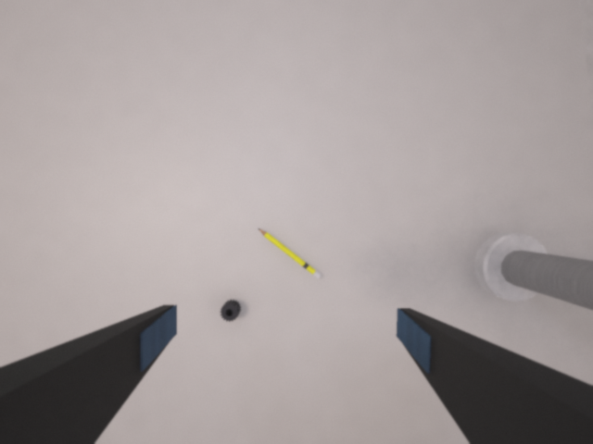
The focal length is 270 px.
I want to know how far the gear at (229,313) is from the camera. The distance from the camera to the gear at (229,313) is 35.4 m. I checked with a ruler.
35.4 m can't be right. It looks like about 35.4 cm.

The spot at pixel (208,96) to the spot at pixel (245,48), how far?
7.9 cm

